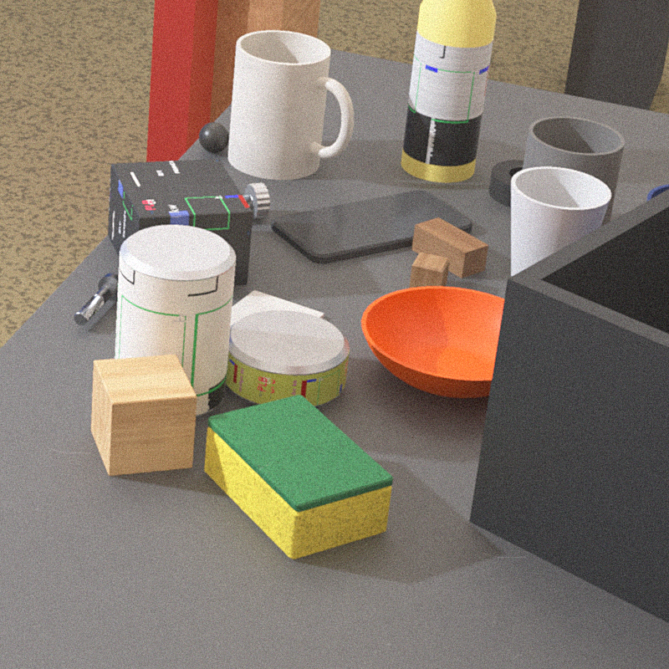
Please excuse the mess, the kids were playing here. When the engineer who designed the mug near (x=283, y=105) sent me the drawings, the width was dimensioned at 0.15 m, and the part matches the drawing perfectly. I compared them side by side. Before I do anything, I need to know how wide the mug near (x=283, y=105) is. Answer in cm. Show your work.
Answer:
True size ≈ 15.0 cm (your figure)
So the width is 15.0 cm.
